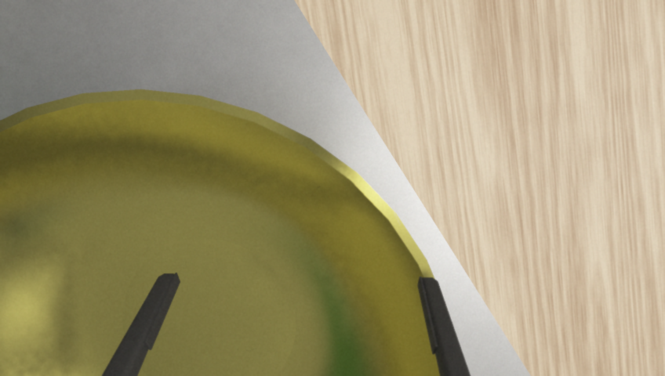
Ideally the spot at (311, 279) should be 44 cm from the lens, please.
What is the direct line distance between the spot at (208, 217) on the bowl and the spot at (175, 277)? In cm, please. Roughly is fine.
6 cm
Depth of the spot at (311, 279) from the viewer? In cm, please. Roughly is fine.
16 cm
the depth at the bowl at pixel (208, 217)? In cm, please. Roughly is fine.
16 cm
